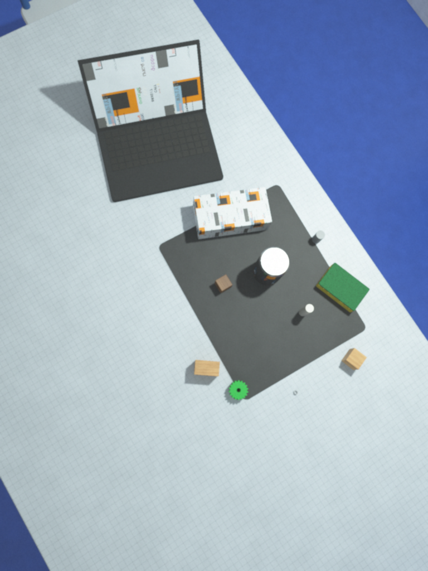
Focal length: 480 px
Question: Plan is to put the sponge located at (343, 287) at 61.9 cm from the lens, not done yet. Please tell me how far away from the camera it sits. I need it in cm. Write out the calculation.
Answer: Actual size ≈ 7.9 cm
Endpoints: (333, 299), (352, 275)
Size in pixels = √((352 − 333)² + (299 − 275)²) = 31 px
Distance = focal length × actual size ÷ size in pixels = 480 × 7.9 ÷ 31 = 122.3 cm
